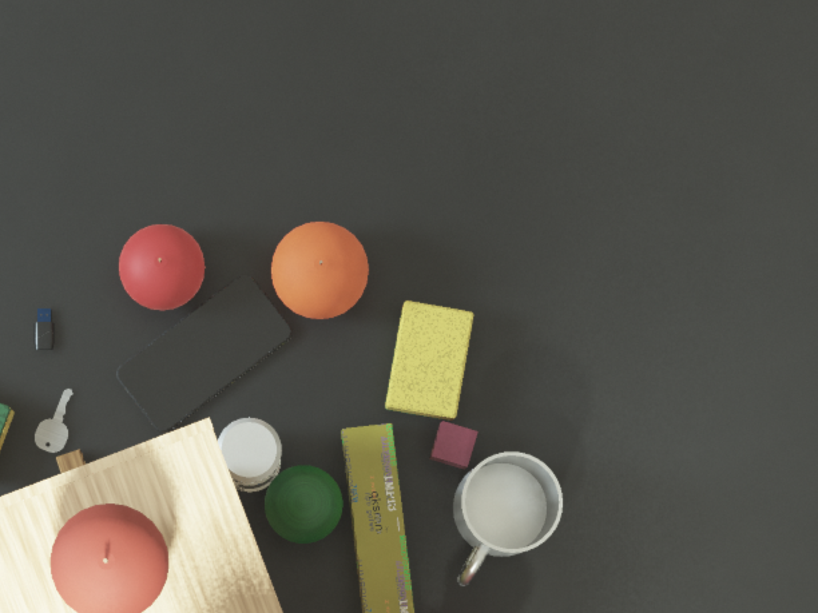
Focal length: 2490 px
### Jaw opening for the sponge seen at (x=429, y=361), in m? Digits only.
0.06

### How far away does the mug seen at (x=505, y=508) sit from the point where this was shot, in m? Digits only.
2.15

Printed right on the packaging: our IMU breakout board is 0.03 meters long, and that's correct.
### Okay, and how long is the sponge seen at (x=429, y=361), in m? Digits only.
0.09

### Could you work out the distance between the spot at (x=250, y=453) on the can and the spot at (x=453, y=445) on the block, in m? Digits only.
0.2

